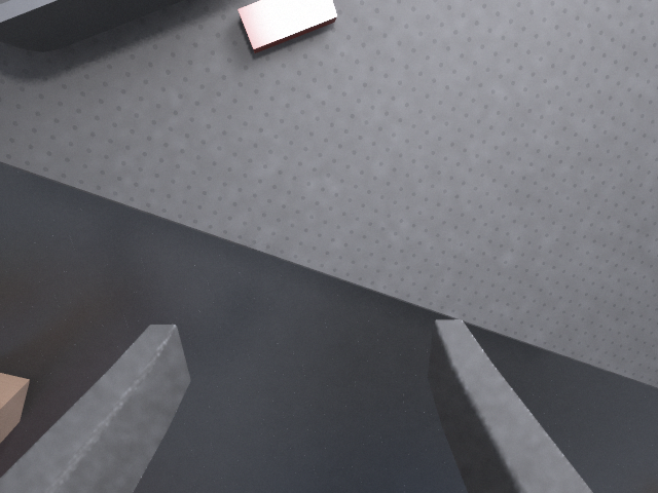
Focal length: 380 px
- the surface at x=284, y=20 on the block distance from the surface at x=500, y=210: 23.9 cm
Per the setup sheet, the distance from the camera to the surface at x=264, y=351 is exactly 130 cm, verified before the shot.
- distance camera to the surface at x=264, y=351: 130 cm
